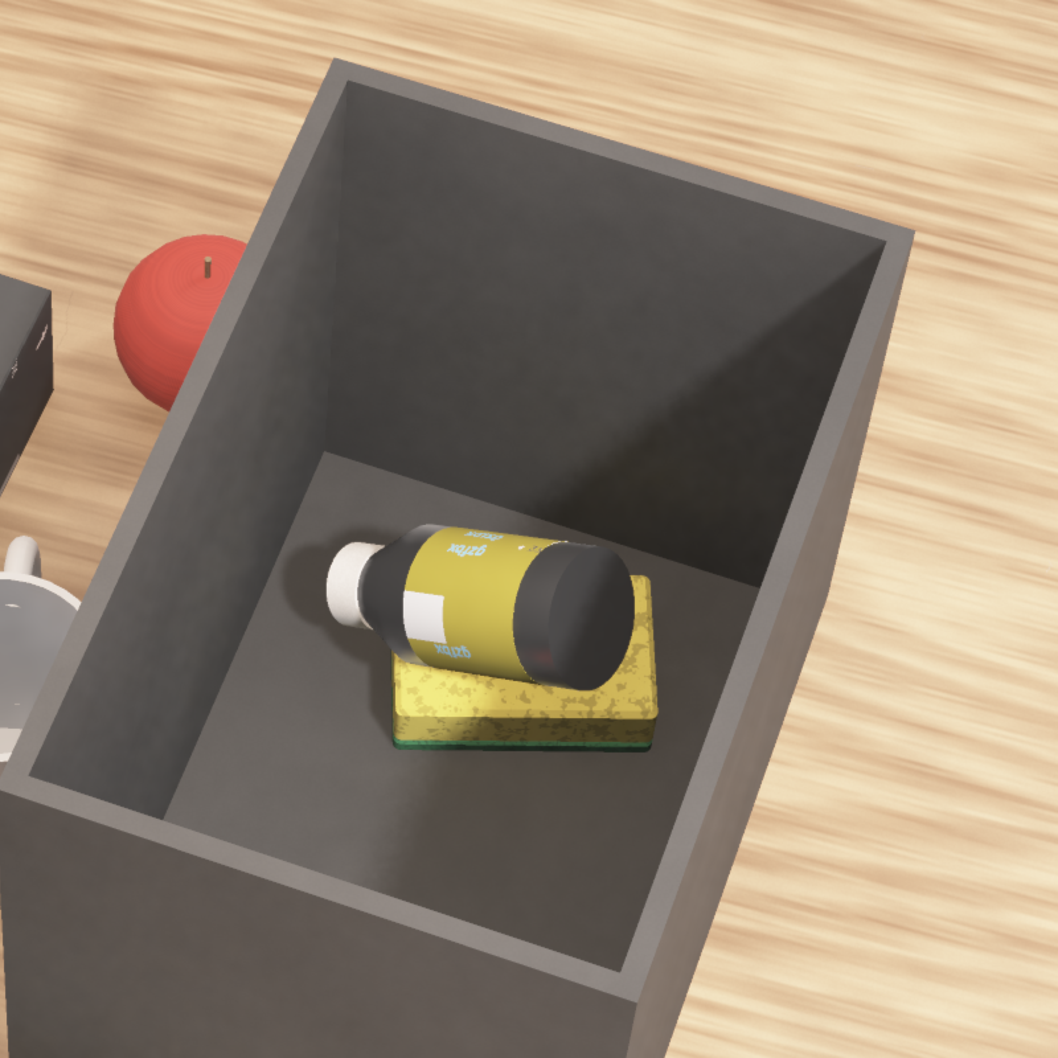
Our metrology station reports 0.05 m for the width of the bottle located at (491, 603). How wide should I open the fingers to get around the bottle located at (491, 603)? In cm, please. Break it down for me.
Physical size ≈ 5.0 cm (your figure)
There's nothing to calculate: the width is 5.0 cm.
